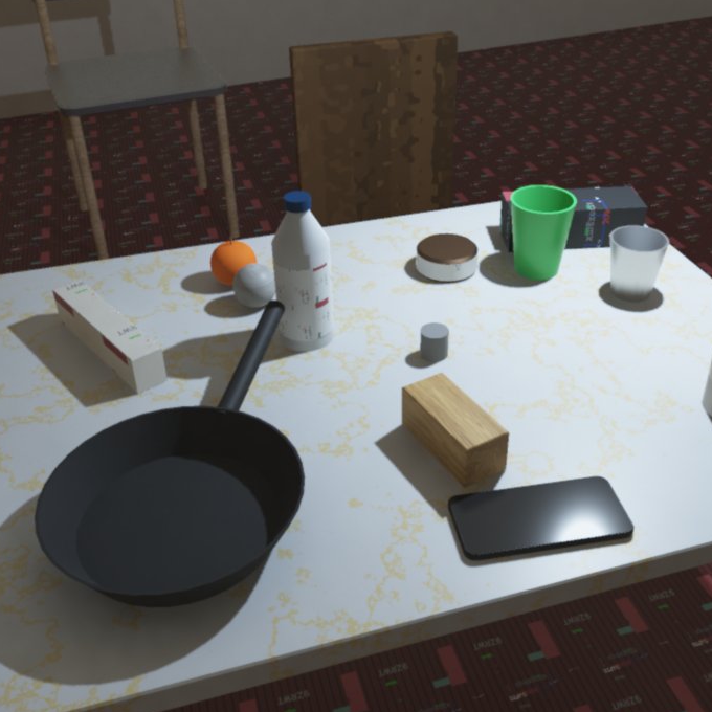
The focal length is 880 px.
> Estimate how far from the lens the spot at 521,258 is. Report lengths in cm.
It's about 117cm away.
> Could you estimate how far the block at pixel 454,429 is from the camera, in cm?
Somewhere near 85.5cm.
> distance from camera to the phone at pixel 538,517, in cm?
81.5cm.
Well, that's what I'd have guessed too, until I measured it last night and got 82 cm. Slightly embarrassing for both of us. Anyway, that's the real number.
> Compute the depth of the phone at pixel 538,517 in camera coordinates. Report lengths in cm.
No need to estimate: it's 82cm.
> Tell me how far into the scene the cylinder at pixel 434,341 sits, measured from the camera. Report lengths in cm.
It's 102.2cm away.
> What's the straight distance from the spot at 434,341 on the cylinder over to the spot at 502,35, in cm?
352.6cm
